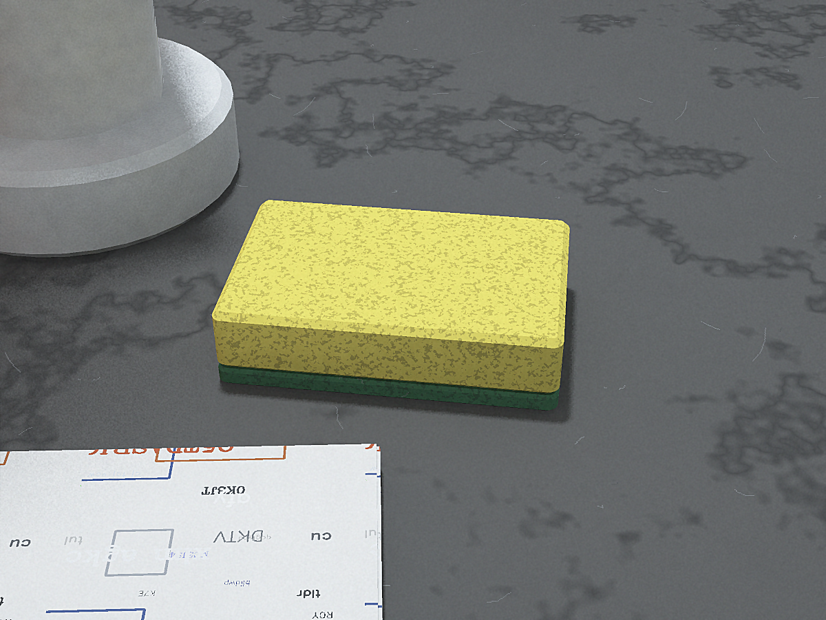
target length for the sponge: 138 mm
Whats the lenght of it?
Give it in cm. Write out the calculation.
Distance from the camera ≈ 36.0 cm
Opposite edges: (224, 288), (565, 316)
Apparent span = √((565 − 224)² + (316 − 288)²) = 342 px
Focal length ≈ 1200 px
True span = distance from the camera × apparent span / focal length = 36.0 × 342 / 1200 = 10.3 cm
